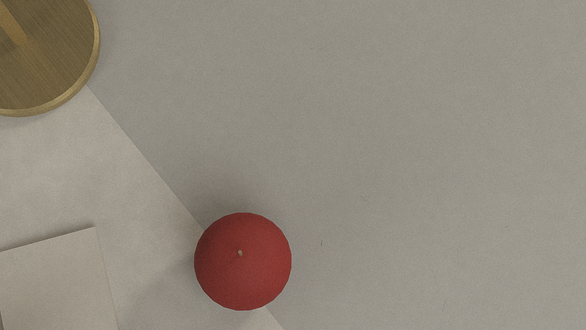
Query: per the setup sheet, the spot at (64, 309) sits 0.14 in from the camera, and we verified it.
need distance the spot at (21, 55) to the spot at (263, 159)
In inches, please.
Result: 8.4 in
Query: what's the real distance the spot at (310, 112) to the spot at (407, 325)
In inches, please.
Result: 7.3 in
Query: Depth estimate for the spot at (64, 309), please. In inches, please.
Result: 0.14 in can't be right. It looks like about 26.2 in.
